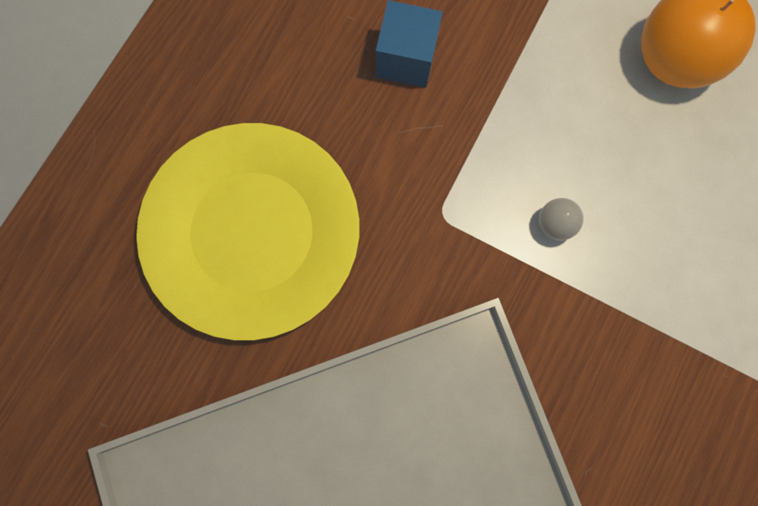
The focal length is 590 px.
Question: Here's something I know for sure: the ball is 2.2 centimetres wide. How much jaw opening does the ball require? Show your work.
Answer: Physical size = 2.2 cm (given)
No estimate is needed, so the answer is 2.2 cm.
